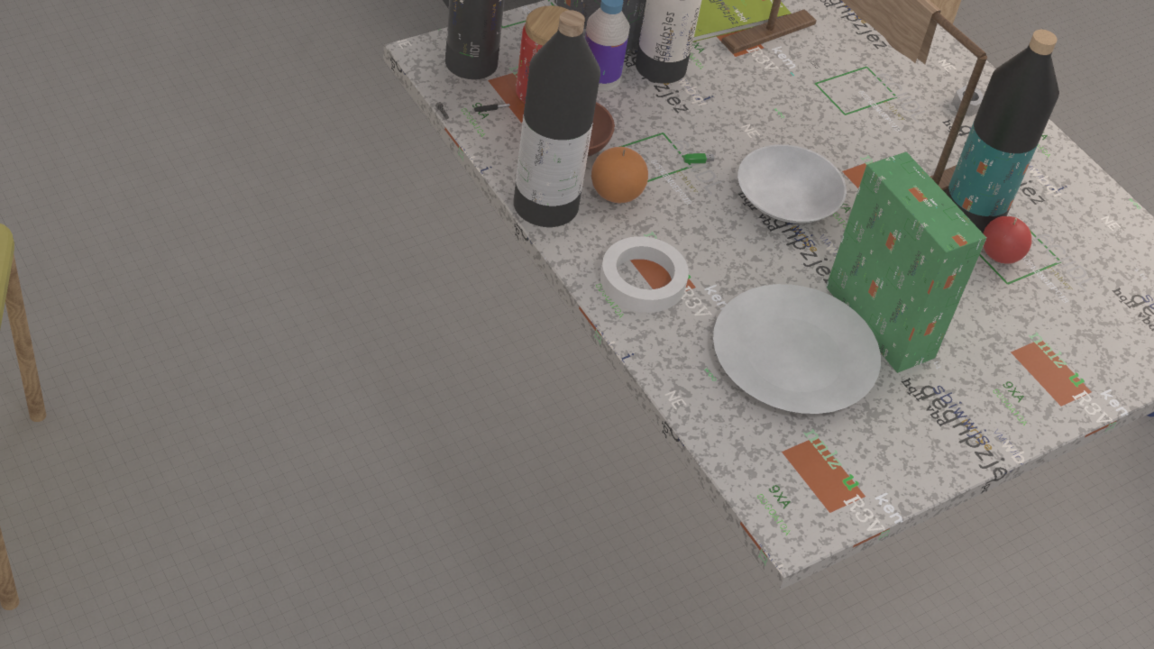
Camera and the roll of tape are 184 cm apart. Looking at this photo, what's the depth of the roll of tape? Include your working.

Distance from the camera ≈ 184.0 cm, as given
No estimate is needed, so the answer is 184.0 cm.
